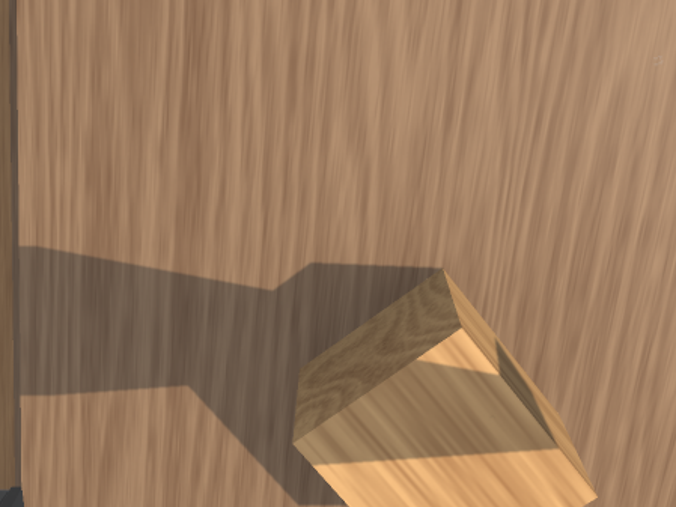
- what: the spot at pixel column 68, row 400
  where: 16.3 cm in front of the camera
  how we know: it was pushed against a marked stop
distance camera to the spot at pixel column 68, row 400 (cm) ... 16.3
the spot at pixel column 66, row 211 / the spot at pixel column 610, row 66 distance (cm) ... 9.5
